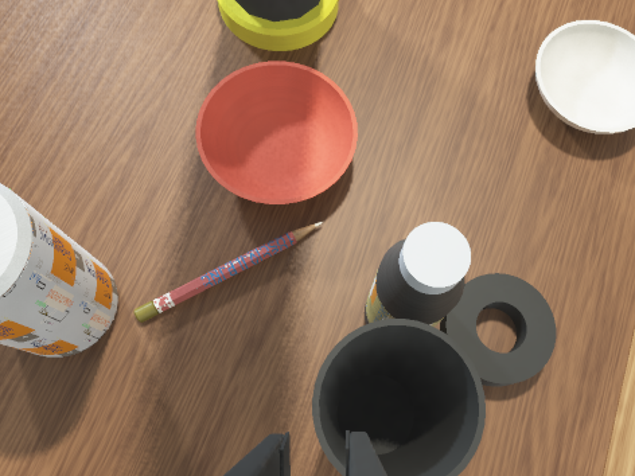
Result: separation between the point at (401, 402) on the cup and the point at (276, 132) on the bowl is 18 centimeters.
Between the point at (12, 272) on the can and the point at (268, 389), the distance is 14 centimeters.
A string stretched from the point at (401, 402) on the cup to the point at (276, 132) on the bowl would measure 18 centimeters.
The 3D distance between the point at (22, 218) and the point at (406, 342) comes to 16 centimeters.
